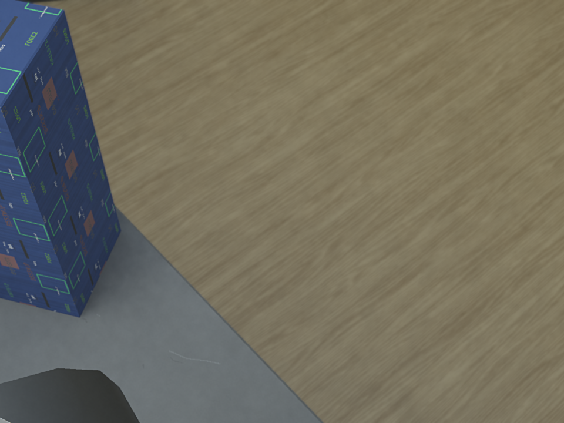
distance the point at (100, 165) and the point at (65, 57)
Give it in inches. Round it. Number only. 4
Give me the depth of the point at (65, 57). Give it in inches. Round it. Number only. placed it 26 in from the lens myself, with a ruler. 26
